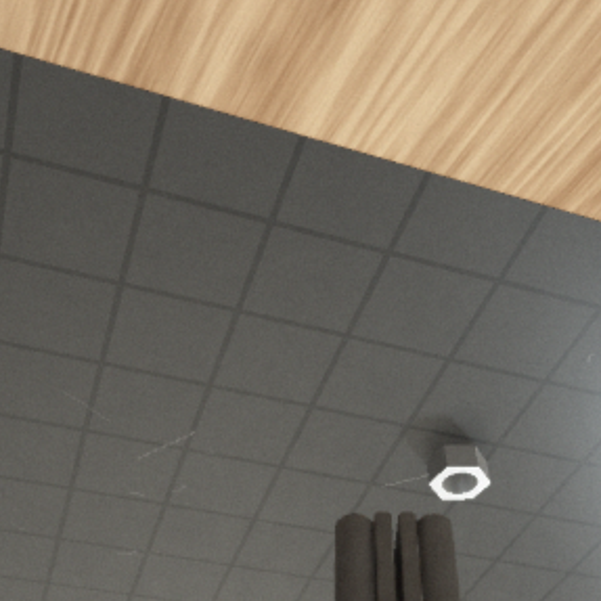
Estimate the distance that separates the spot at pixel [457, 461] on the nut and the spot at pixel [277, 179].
It comes to 10.8 centimetres.

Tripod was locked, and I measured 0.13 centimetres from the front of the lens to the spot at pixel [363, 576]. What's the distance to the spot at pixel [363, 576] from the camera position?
0.13 centimetres can't be right. It looks like about 10.9 centimetres.

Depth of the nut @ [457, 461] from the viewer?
Depth: 25.4 centimetres.

